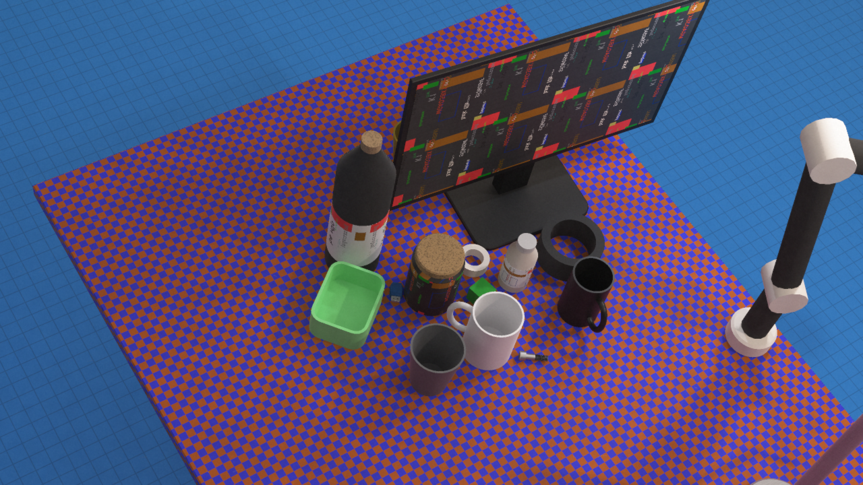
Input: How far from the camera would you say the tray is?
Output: 2.02 metres.
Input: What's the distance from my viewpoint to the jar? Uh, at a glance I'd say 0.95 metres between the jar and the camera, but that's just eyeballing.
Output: 1.93 metres.
